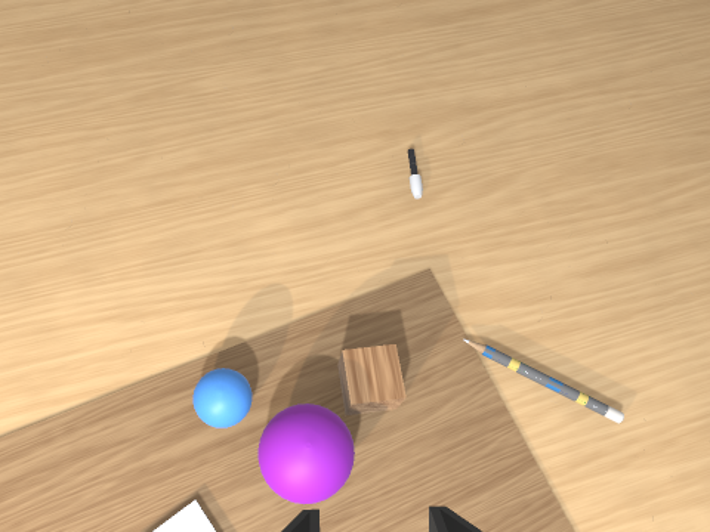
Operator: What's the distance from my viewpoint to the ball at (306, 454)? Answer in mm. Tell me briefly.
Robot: Depth: 404 millimetres.
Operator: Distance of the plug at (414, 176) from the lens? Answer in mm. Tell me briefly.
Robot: Roughly 571 millimetres from the viewpoint.
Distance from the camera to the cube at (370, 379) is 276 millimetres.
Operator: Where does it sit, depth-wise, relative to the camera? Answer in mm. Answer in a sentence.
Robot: The answer is 276 millimetres.
